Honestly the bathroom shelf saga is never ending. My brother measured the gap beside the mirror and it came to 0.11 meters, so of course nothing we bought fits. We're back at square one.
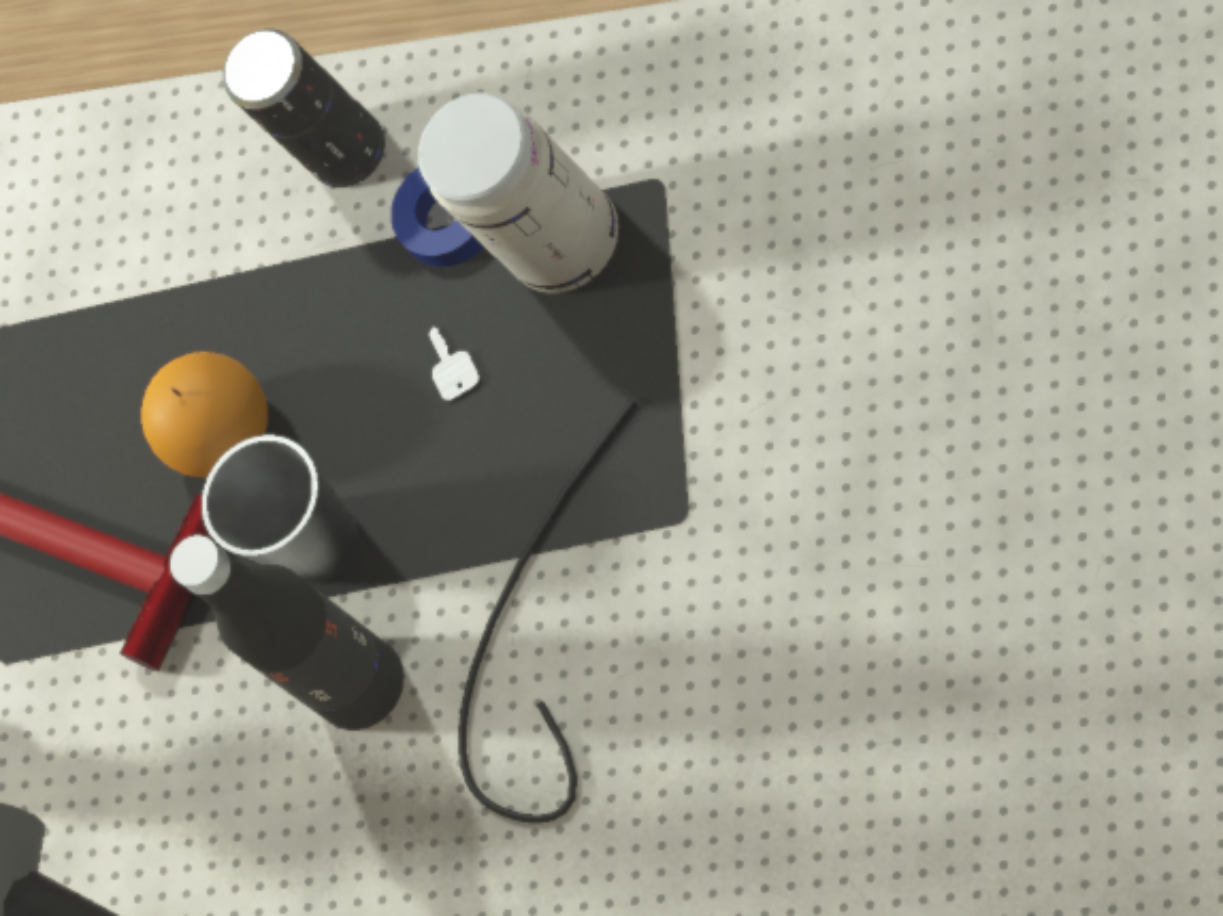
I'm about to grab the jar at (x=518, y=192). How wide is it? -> 0.07 meters
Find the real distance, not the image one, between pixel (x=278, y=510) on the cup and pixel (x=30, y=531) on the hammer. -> 0.17 meters
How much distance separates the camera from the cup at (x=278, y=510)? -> 3.51 meters
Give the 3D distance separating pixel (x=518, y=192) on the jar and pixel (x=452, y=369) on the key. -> 0.17 meters
